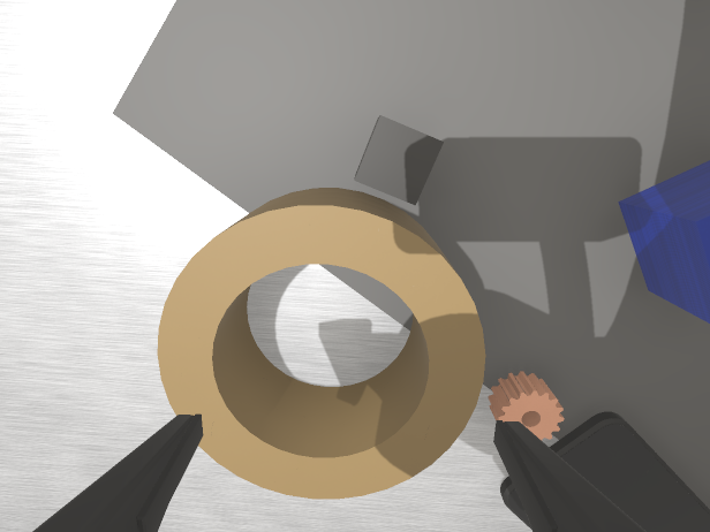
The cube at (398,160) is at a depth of 15.4 cm.
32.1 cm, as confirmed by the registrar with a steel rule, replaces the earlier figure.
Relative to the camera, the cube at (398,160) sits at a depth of 32.1 cm.
